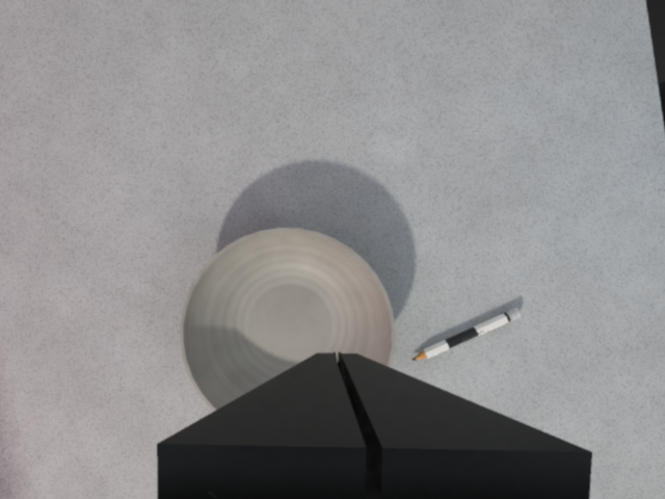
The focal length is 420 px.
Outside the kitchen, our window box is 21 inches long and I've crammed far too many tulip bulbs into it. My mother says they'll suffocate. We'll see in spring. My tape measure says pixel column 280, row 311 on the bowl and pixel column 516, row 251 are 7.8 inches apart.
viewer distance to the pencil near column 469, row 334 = 13.4 inches
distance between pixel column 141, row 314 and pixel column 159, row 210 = 3.5 inches
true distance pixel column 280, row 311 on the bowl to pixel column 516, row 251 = 7.8 inches
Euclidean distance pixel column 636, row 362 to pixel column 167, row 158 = 16.4 inches
